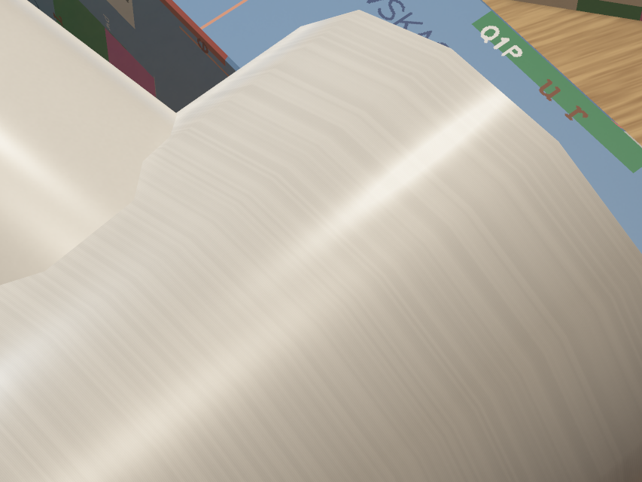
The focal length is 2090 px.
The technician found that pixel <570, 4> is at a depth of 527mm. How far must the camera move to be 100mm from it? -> That comes to 427mm.
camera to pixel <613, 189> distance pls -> Depth: 319mm.
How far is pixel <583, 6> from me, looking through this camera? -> 527mm.
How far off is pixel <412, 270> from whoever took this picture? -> 208mm from the camera.
